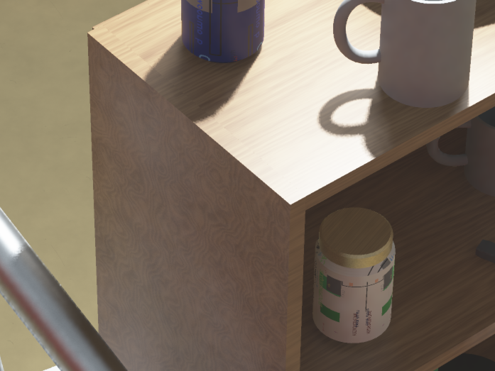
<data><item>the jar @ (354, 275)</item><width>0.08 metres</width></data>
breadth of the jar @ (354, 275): 0.08 metres
